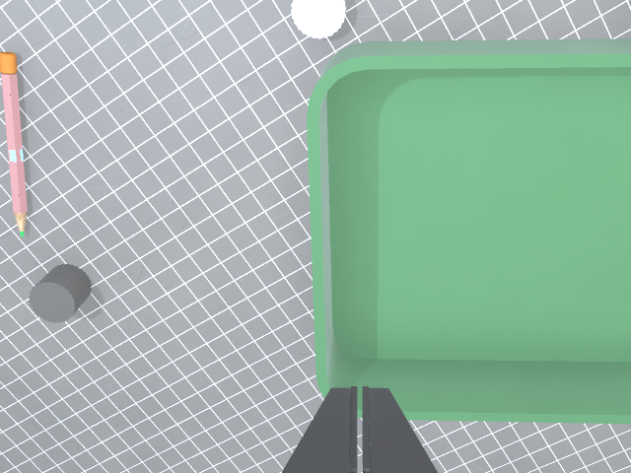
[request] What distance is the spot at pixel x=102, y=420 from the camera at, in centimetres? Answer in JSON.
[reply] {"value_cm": 51.7}
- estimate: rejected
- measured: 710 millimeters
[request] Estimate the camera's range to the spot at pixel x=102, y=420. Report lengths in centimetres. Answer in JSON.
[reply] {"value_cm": 71}
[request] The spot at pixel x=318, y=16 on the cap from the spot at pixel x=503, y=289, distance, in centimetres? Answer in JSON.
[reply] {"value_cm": 29.2}
